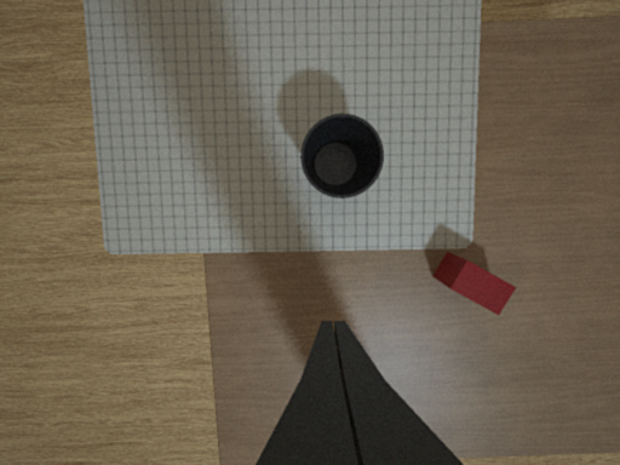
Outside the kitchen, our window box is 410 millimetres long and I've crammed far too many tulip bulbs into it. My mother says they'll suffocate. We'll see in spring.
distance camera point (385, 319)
Maybe 458 millimetres.
